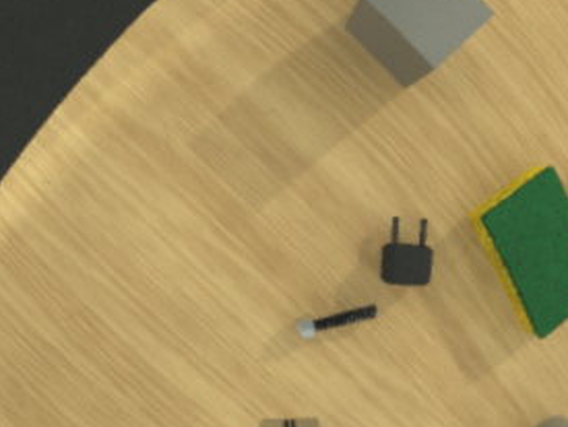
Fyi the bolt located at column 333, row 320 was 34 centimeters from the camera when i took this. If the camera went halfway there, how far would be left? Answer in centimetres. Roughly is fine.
17 centimeters

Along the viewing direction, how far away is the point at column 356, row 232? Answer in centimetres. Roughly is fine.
approximately 35 centimeters

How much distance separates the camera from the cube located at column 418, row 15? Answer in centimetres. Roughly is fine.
approximately 27 centimeters

